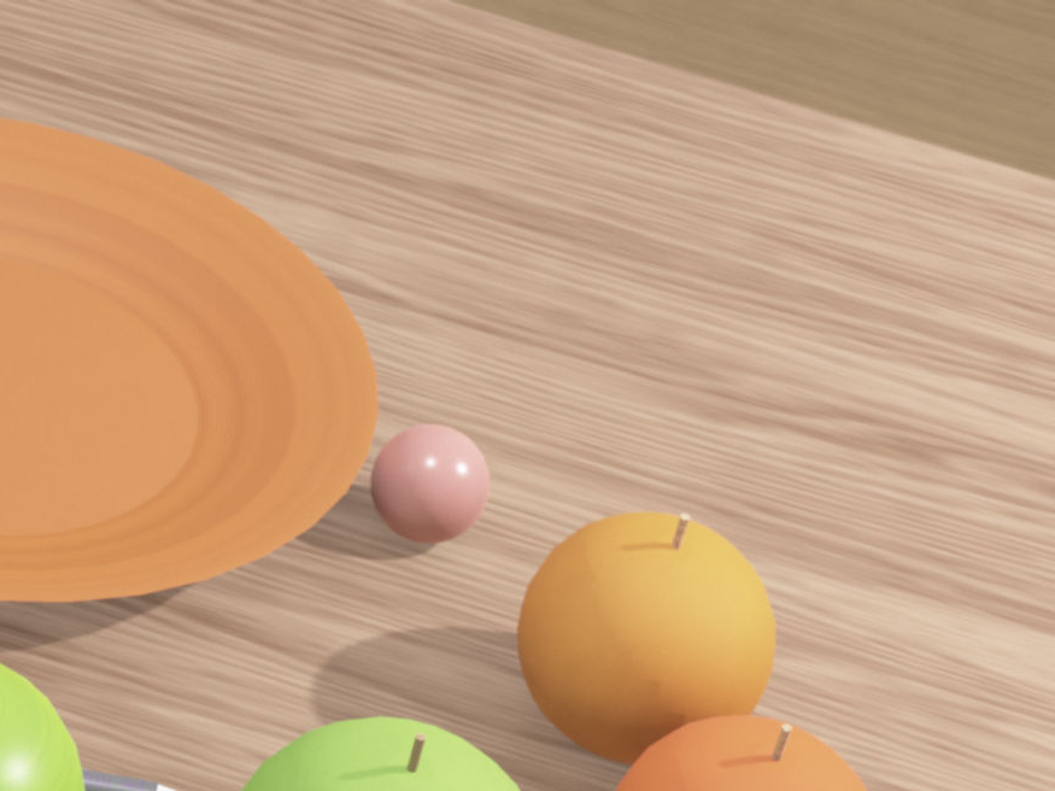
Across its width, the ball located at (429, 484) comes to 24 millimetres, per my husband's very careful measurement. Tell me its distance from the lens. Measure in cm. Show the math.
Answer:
True span: about 2.4 cm (from the question)
Edges: (388, 442), (471, 524)
Apparent span = sqrt((471 - 388)^2 + (524 - 442)^2) = 117 px
Focal length: about 3590 px
Depth = focal length * true span / apparent span = 3590 * 2.4 / 117 = 73.6 cm
